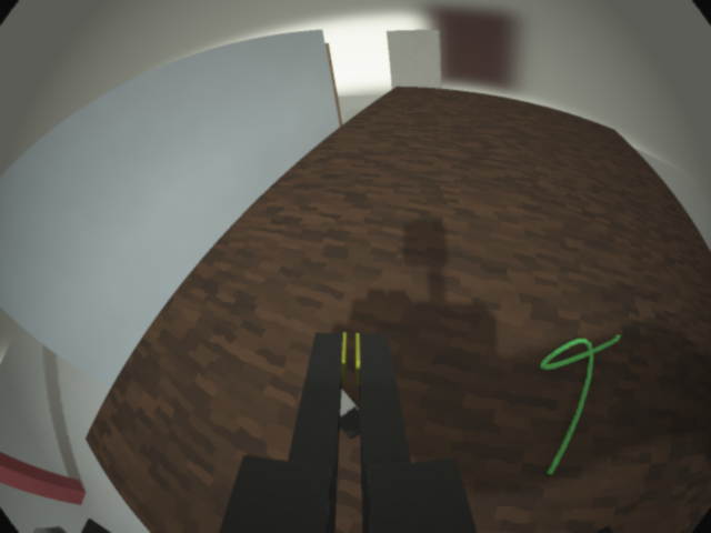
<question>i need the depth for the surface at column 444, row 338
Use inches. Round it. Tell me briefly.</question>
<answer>Roughly 8 inches from the viewpoint.</answer>
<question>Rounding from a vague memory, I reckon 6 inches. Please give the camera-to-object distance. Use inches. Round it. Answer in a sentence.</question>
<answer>That's 8 inches.</answer>
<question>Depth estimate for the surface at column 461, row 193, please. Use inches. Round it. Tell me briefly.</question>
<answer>Maybe 13 inches.</answer>
